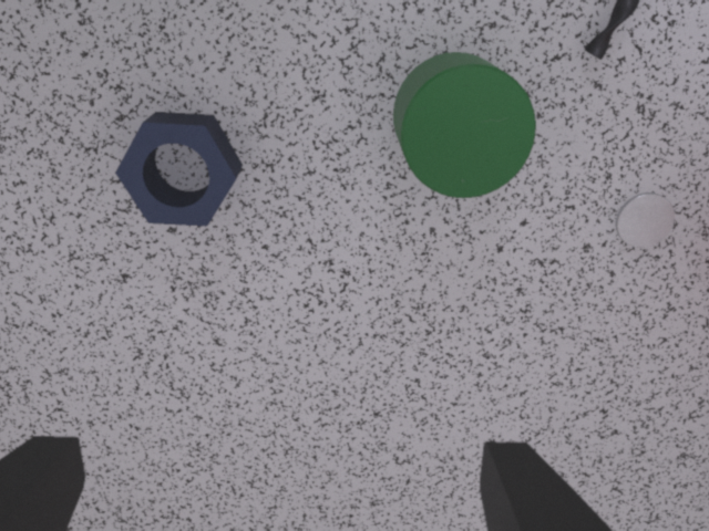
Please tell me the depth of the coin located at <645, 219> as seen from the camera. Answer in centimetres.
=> 23.6
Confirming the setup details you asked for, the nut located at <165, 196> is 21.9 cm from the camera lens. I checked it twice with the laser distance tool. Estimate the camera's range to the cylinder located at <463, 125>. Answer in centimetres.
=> 19.3
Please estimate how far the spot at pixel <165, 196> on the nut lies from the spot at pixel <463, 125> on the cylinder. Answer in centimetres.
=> 9.7
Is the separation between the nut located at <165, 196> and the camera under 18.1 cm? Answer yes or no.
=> no
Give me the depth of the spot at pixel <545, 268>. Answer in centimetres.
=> 24.5
